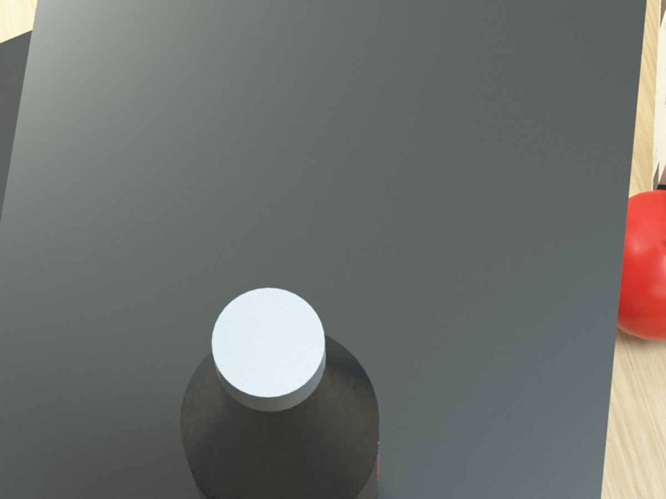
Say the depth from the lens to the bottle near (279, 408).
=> About 687 mm
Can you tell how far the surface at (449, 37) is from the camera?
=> About 949 mm
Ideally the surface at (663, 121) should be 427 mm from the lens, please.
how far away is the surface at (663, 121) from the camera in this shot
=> About 1355 mm
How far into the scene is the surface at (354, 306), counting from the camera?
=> About 920 mm
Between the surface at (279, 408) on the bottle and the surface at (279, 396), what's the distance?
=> About 13 mm
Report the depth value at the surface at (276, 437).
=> About 718 mm
